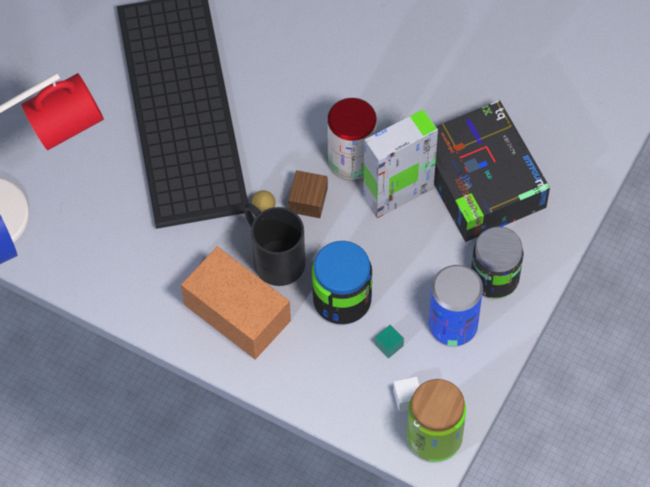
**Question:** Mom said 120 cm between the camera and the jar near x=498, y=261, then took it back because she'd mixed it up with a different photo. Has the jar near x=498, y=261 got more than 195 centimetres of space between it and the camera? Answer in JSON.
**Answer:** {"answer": true}

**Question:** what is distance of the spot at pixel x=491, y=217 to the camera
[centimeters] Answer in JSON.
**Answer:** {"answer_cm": 292}

